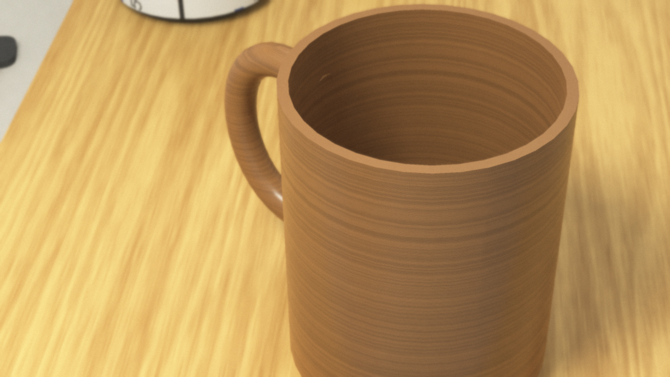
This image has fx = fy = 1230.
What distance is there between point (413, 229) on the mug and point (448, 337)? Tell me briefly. About 3.8 centimeters, straight-line.
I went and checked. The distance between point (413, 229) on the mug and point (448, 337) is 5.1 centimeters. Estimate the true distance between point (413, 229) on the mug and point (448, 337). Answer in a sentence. I'll go with the given 5.1 centimeters.
